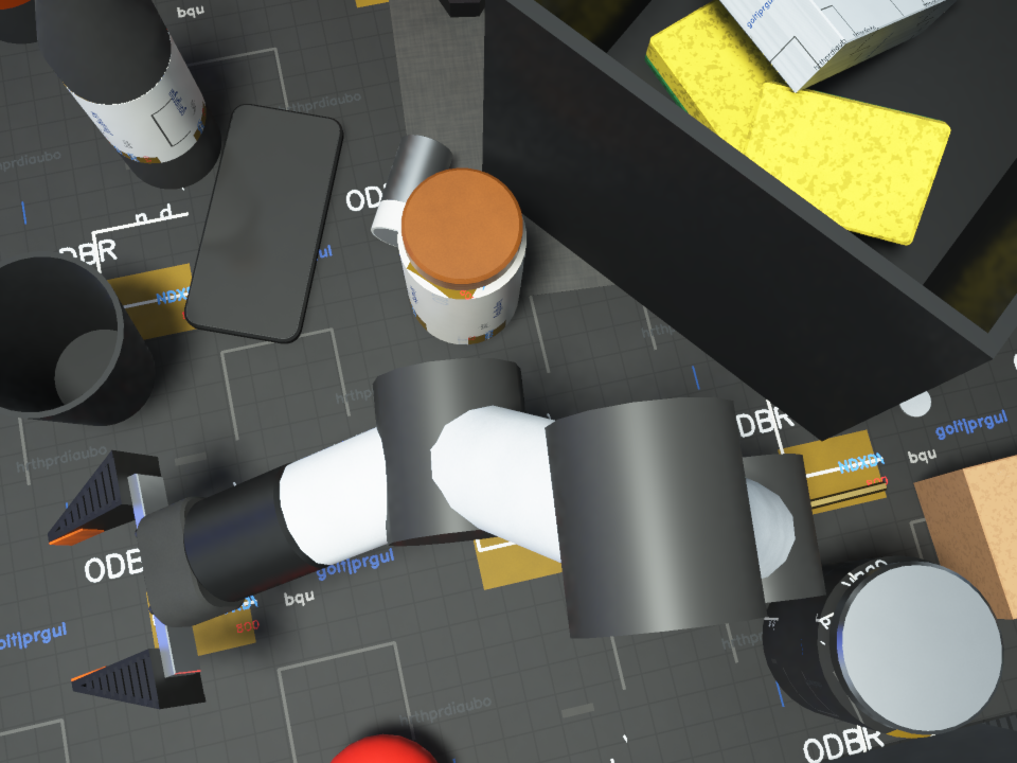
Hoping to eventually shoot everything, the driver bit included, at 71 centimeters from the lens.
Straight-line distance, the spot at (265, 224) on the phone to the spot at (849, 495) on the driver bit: 38.4 centimeters.
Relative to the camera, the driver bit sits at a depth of 64 centimeters.
